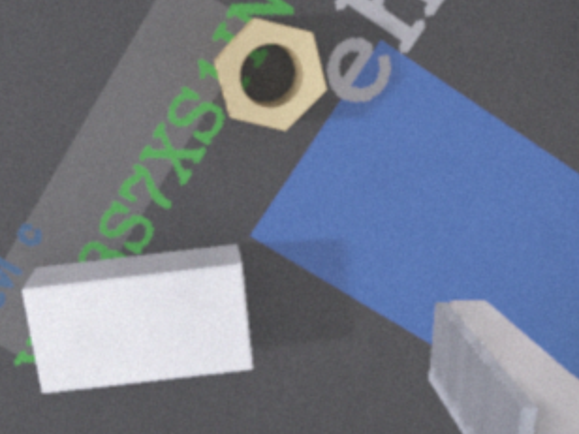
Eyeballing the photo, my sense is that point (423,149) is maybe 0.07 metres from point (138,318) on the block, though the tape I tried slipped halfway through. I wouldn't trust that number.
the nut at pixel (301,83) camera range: 0.22 metres.
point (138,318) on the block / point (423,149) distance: 0.118 metres.
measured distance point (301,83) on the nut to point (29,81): 0.093 metres.
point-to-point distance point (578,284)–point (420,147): 0.084 metres.
